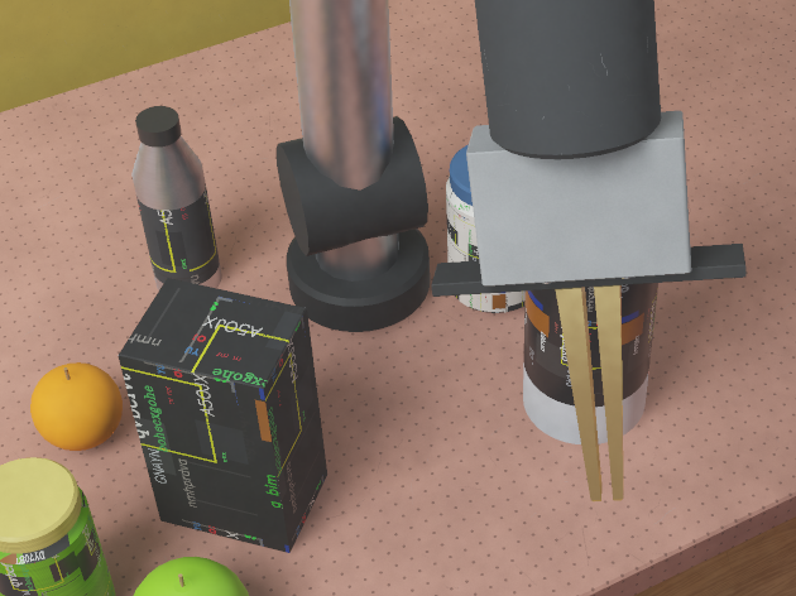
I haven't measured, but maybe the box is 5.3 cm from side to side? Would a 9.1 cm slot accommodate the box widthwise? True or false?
False.
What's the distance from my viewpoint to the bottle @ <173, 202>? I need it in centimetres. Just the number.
111.7
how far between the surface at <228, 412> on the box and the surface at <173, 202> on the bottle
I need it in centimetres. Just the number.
24.2
